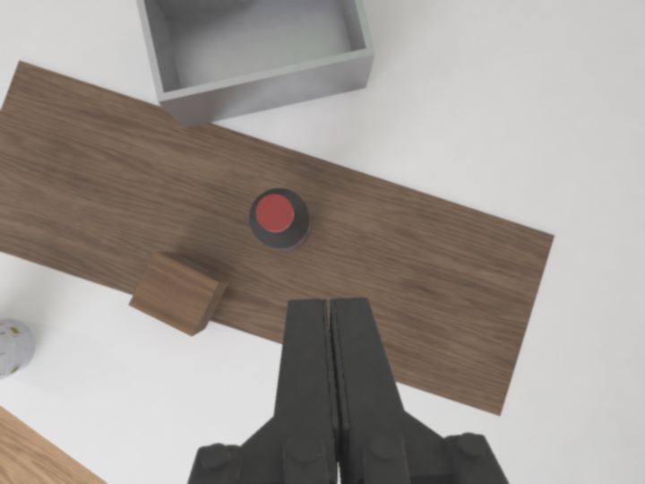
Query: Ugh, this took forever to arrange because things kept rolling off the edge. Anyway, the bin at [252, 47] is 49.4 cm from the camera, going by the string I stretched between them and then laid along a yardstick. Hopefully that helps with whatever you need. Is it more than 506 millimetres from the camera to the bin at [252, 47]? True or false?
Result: false
